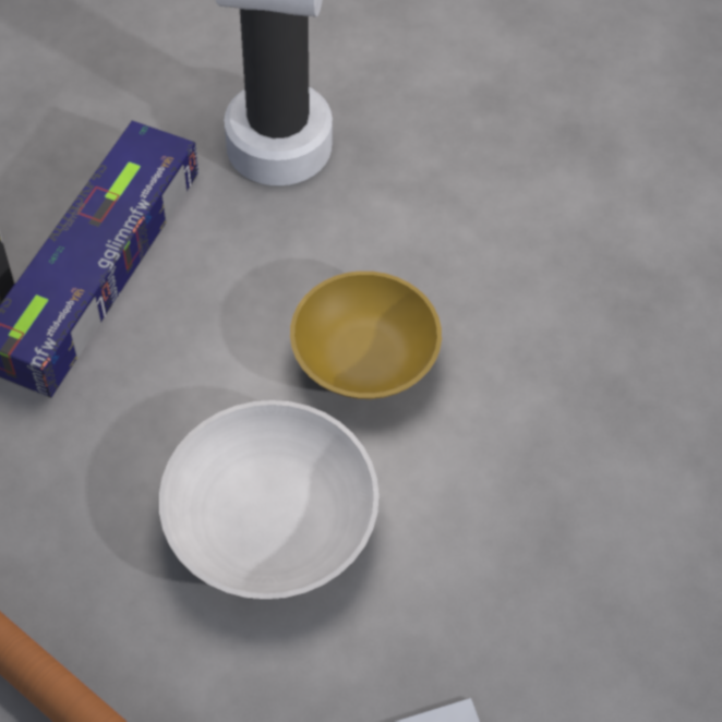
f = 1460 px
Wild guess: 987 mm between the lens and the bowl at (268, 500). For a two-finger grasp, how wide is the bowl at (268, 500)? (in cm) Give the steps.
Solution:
Distance ≈ 84.1 cm
Opposite edges: (159, 499), (377, 499)
Apparent size = 377 − 159 = 218 px
Real size = distance × apparent size ÷ focal length = 84.1 × 218 ÷ 1460 = 12.6 cm
